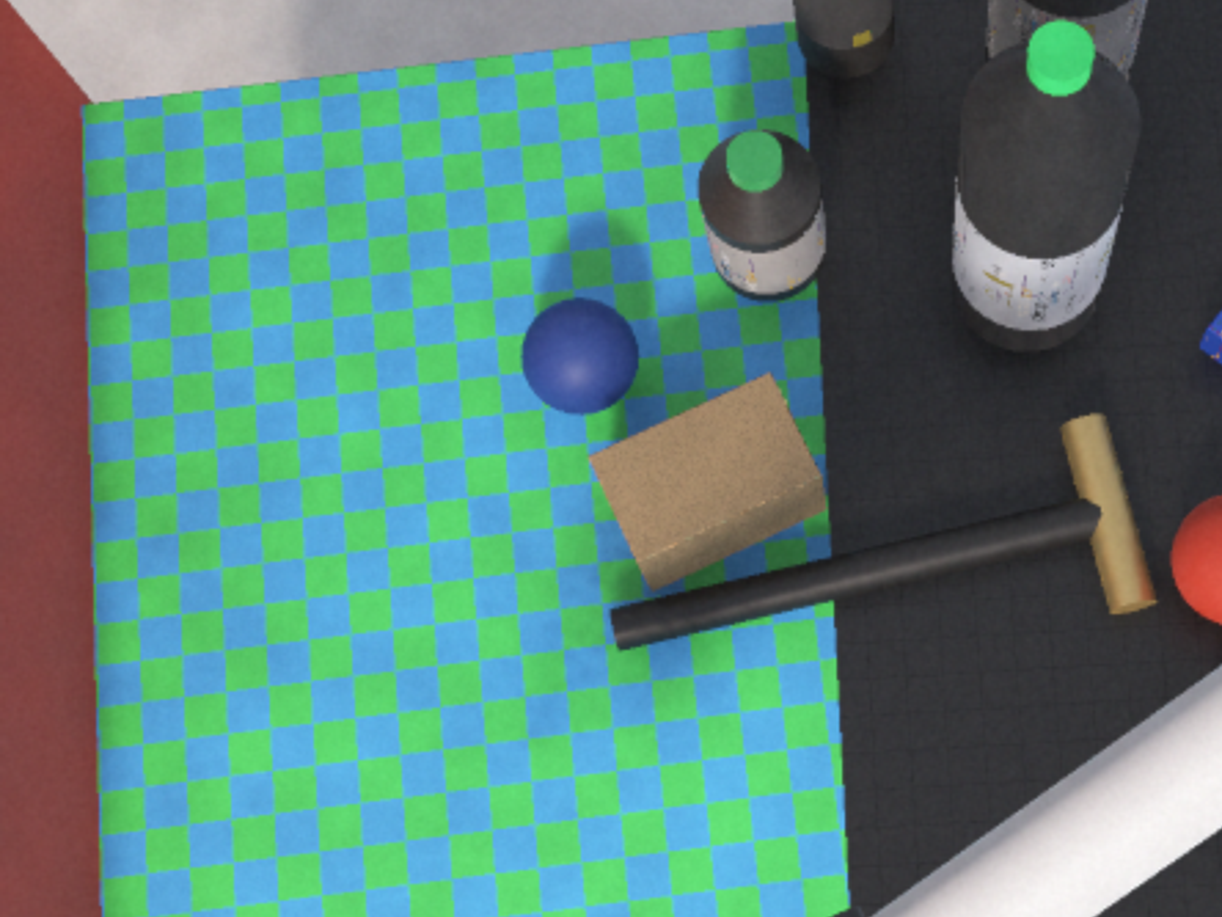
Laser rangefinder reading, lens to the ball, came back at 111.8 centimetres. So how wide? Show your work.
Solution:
Depth ≈ 111.8 cm (your figure)
Edges: (521, 356), (637, 356)
Size in pixels = 637 − 521 = 116 px
Focal length ≈ 2250 px
Real size = depth × size in pixels / focal length = 111.8 × 116 / 2250 = 5.8 cm
